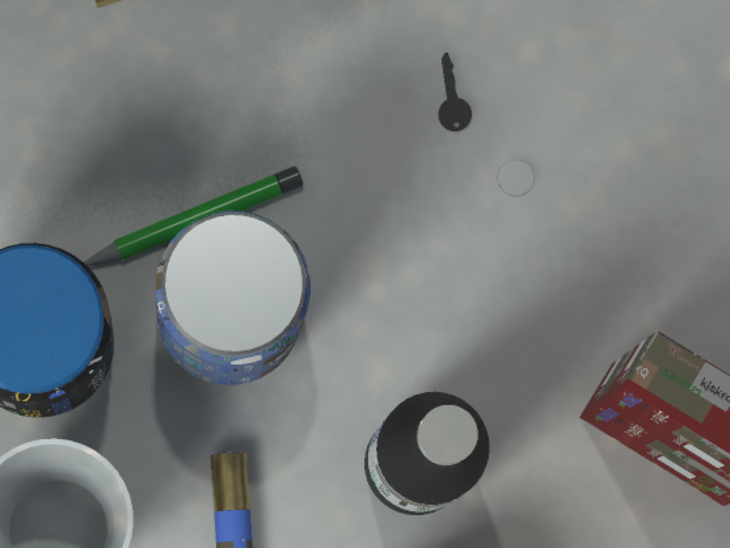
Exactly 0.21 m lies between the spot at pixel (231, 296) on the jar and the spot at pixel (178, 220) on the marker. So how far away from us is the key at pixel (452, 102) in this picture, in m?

2.66

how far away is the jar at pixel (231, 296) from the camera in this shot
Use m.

2.43

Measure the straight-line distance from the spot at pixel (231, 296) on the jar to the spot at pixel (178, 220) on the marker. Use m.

0.21

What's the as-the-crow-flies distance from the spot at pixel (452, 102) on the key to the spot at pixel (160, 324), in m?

0.32

